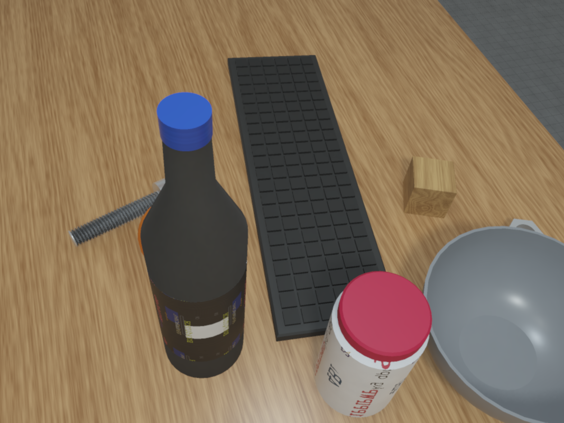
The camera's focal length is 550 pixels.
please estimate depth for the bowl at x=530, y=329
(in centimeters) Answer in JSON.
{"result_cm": 57.2}
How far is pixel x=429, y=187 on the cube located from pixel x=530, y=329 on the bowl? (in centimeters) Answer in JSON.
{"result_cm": 18.6}
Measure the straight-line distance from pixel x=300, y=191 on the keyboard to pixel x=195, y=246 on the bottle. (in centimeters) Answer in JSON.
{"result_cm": 29.9}
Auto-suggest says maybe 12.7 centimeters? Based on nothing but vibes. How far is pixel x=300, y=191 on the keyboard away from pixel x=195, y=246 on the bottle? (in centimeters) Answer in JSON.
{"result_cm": 29.9}
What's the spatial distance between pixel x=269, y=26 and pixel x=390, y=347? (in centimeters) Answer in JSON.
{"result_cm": 61.9}
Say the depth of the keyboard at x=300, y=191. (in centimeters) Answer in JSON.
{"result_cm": 64.9}
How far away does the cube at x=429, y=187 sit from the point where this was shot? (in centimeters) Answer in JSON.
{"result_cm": 62.5}
